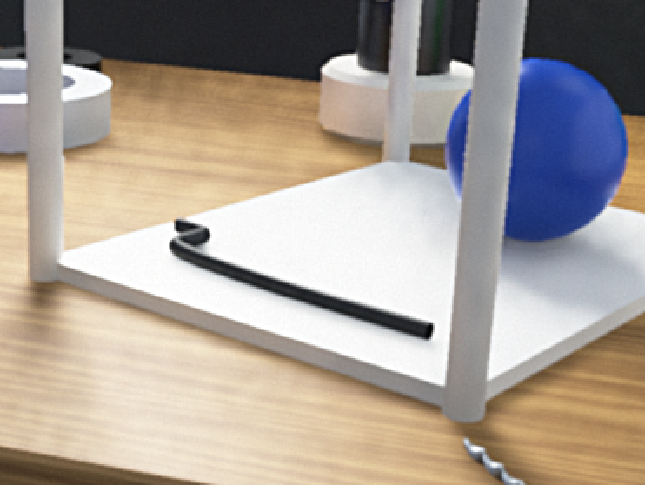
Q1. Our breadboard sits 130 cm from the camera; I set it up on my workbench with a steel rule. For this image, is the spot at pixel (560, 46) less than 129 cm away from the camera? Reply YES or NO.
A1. YES

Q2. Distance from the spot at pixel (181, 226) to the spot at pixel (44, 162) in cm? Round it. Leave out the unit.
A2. 7

